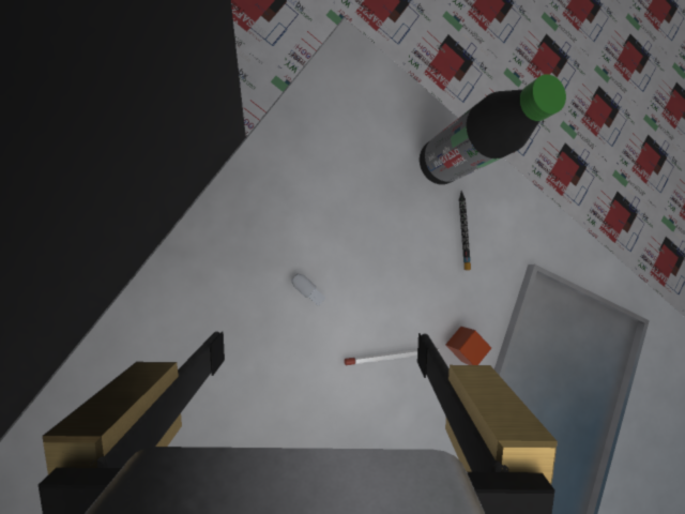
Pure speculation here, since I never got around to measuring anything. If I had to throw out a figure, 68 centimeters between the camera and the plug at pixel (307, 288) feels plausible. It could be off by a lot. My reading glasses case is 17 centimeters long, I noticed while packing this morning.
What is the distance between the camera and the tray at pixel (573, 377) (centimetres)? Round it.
44 centimeters
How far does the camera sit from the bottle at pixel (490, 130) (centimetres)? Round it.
29 centimeters
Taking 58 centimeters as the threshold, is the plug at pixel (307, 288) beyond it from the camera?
no
